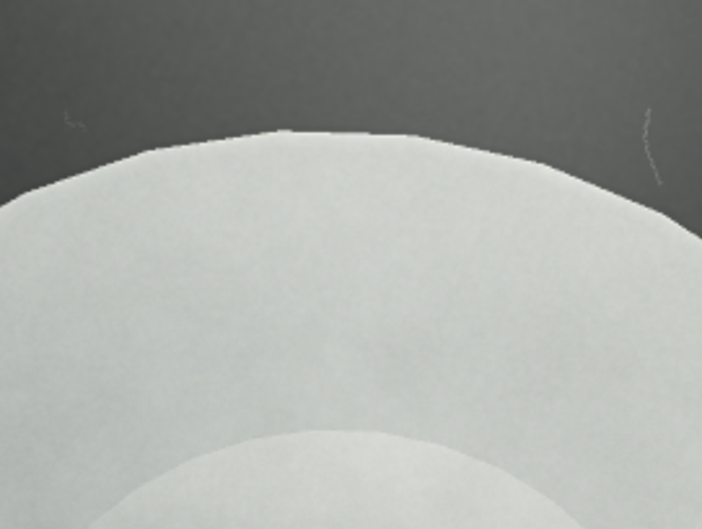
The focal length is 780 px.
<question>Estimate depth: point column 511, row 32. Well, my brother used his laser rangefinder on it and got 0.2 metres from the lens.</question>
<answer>0.2 metres</answer>
